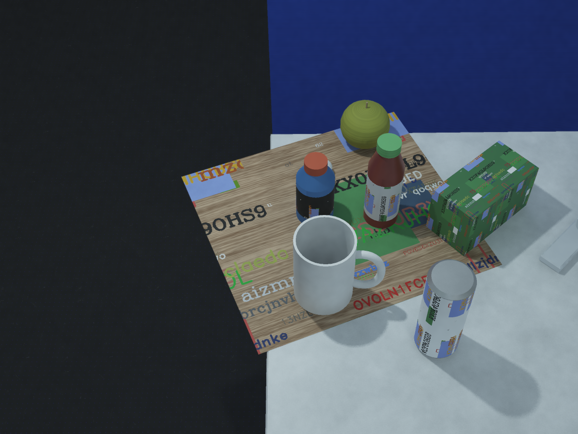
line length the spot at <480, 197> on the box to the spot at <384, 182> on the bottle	12 centimetres
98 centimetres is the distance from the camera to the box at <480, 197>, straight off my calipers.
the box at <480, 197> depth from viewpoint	98 centimetres
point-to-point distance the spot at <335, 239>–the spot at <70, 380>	90 centimetres
